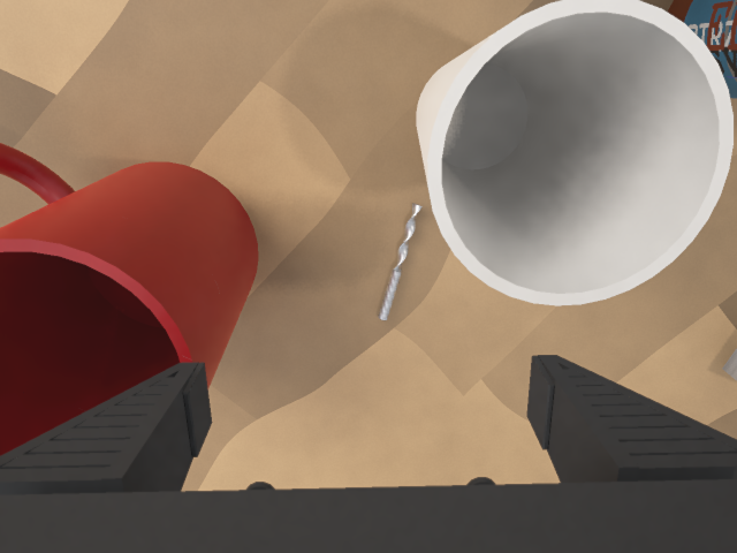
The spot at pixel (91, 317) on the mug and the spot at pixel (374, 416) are 13 cm apart.
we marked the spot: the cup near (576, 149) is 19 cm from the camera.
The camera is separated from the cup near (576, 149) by 19 cm.
